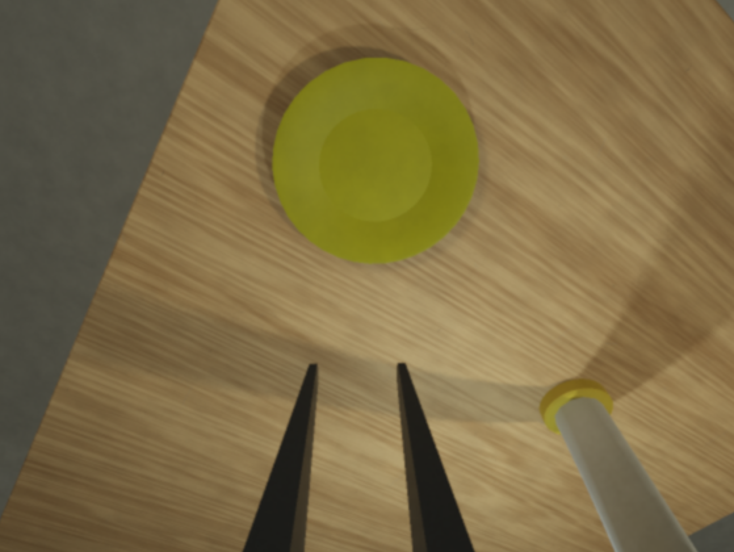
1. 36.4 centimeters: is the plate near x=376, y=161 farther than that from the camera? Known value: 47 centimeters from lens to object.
yep
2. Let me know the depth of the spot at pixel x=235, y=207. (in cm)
approx. 49.9 centimeters
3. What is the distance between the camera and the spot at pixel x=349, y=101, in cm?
approx. 43.3 centimeters
